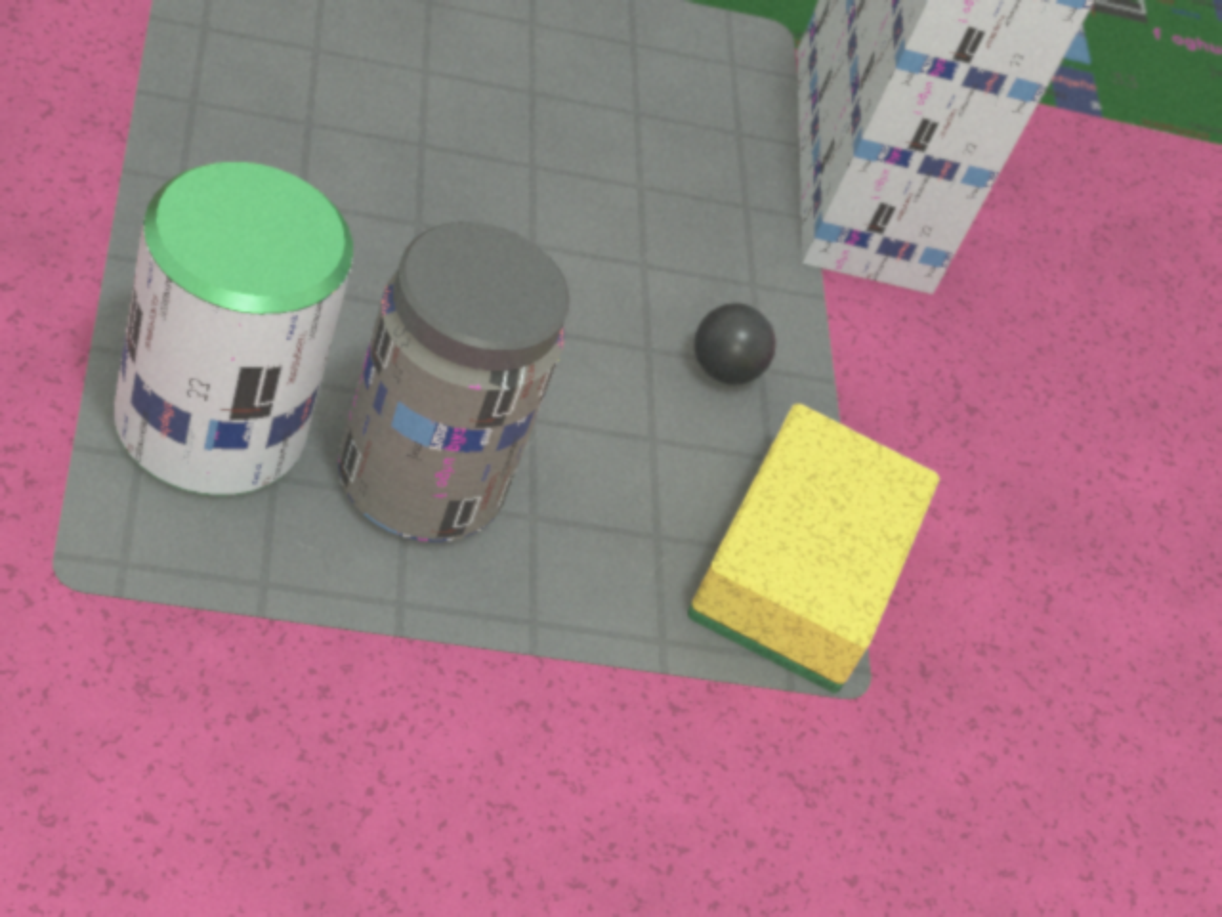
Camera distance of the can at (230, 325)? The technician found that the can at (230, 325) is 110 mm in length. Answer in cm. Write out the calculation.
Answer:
Real size ≈ 11.0 cm (as stated)
Edge pixels: (197, 491), (263, 165)
Apparent size = sqrt((263 - 197)^2 + (491 - 165)^2) = 333 px
Focal length ≈ 2180 px
Depth = focal length * real size / apparent size = 2180 * 11.0 / 333 = 72.0 cm
